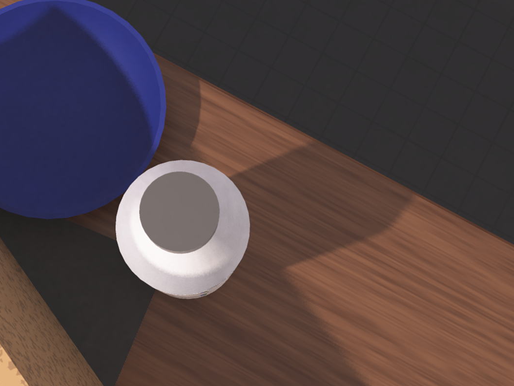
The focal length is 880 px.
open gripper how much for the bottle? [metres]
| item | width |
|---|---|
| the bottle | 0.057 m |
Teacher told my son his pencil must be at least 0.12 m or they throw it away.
0.057 m
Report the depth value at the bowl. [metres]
0.519 m
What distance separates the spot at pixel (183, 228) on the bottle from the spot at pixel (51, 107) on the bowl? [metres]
0.219 m
